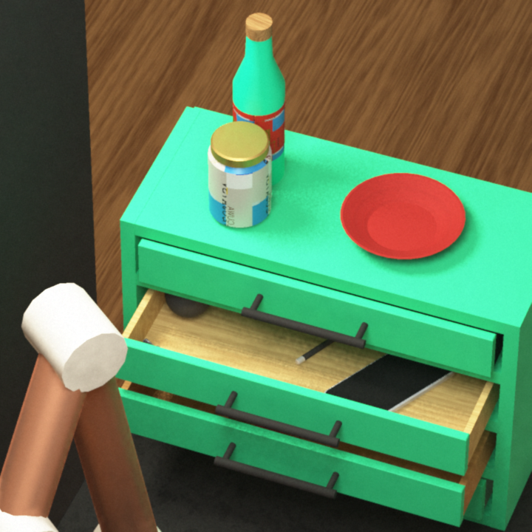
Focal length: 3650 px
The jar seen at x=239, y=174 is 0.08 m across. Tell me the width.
0.08 m

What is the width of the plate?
about 0.16 m

